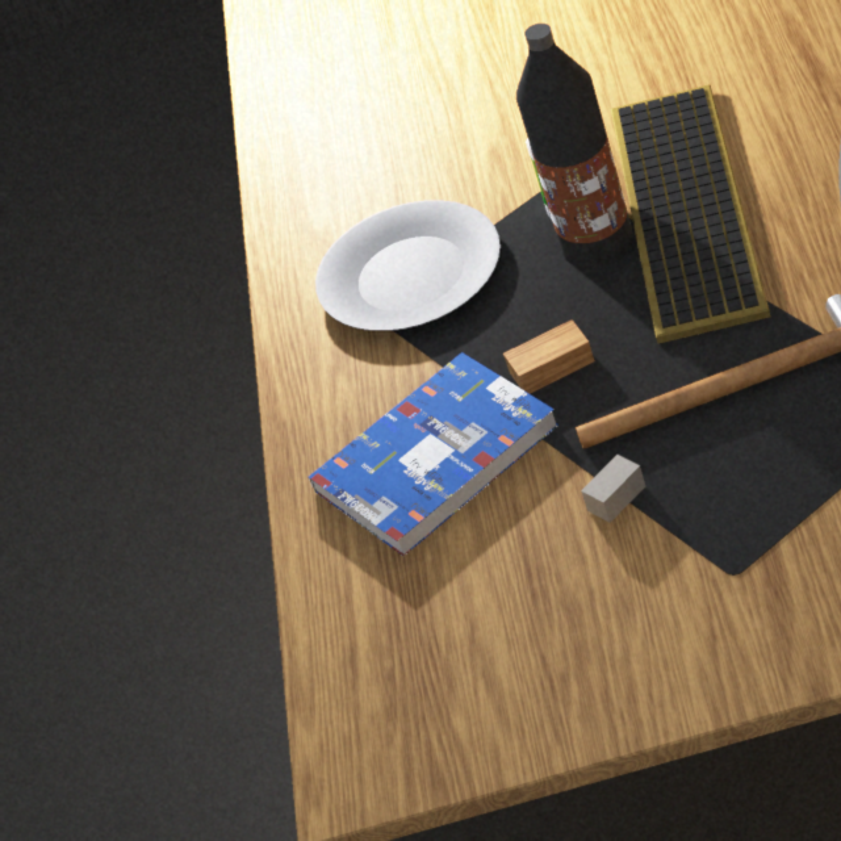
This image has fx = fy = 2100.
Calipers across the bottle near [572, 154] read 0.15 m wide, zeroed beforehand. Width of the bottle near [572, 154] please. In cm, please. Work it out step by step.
Actual size = 15.0 cm, as given
So the width is 15.0 cm.
